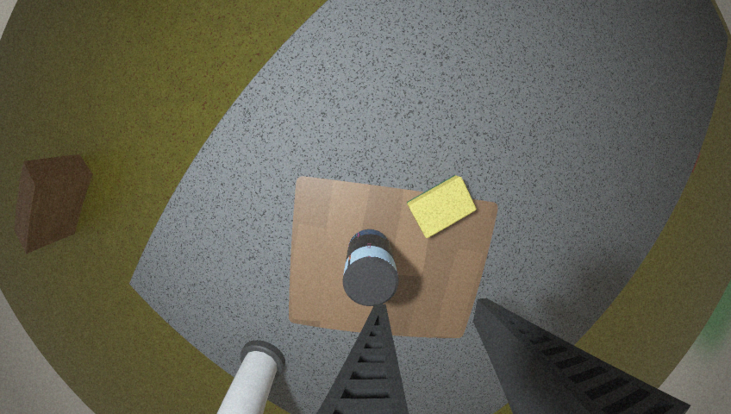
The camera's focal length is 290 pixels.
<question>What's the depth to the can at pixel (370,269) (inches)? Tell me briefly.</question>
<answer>About 12.8in.</answer>
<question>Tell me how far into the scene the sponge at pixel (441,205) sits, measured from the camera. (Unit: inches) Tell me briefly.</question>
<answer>It's about 16in away.</answer>
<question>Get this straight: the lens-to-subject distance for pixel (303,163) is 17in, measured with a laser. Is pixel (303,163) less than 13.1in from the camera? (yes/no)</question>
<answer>no</answer>
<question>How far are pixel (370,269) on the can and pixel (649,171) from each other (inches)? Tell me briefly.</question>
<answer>Straight line: 26.1in.</answer>
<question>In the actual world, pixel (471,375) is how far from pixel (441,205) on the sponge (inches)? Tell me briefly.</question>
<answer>15.5in</answer>
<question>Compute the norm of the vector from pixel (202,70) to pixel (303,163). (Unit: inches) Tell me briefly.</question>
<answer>49.1in</answer>
